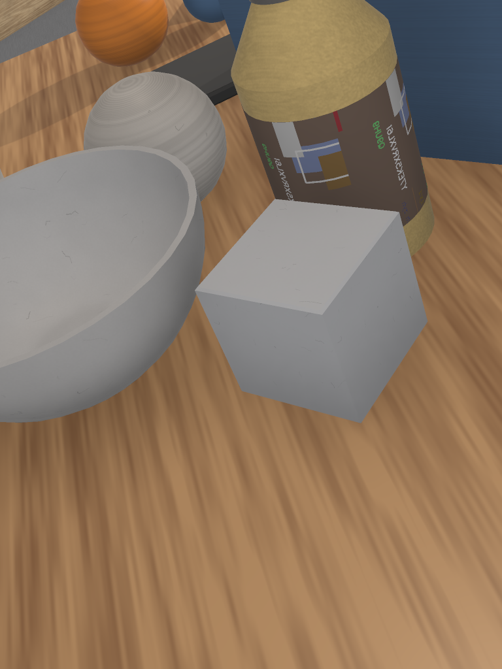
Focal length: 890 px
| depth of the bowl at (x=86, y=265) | 40 cm |
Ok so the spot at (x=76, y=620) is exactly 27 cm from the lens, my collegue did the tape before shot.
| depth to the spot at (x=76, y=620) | 27 cm |
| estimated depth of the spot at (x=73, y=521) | 30 cm |
